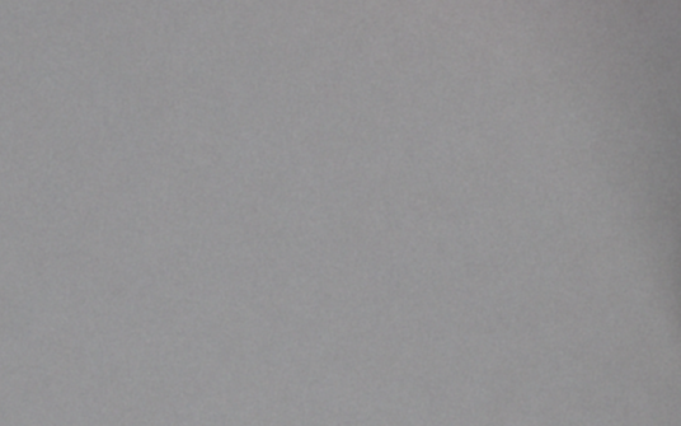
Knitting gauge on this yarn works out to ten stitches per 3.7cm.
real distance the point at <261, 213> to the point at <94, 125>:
4.7cm
